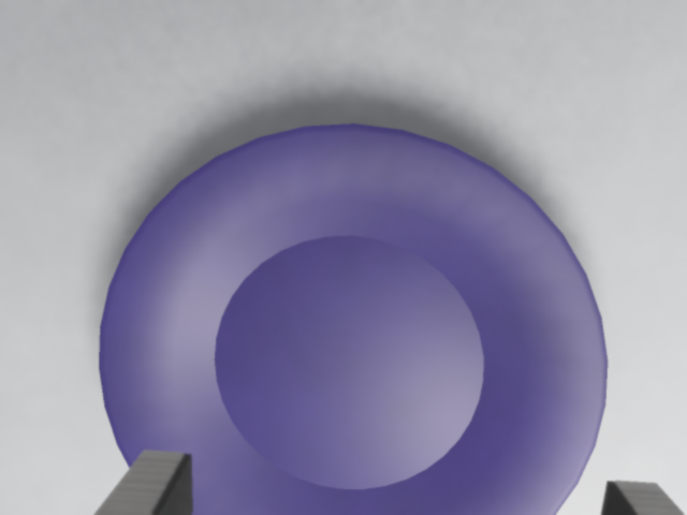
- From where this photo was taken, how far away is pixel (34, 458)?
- Roughly 0.259 m.
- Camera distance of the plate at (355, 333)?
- Roughly 0.228 m.
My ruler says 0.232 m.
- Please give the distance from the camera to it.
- 0.232 m.
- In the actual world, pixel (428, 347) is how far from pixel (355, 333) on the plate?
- Roughly 0.033 m.
